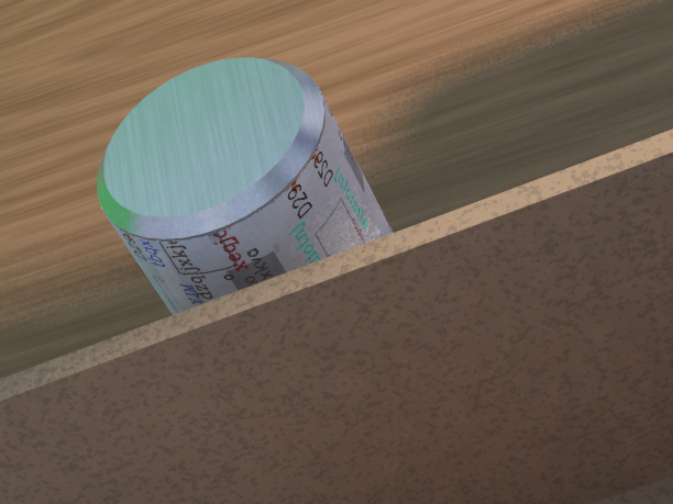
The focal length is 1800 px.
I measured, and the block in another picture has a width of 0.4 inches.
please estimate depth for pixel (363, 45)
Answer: about 26.6 inches
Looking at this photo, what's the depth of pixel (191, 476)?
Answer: about 18.4 inches
